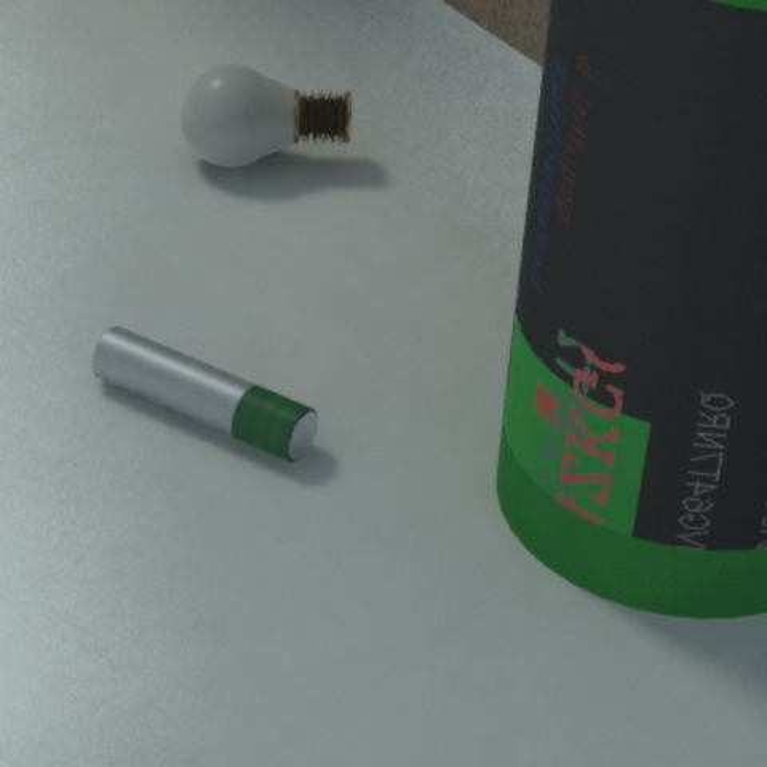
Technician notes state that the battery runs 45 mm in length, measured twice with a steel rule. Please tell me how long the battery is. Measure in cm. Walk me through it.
Physical size = 4.5 cm (from the question)
There's nothing to calculate: the length is 4.5 cm.
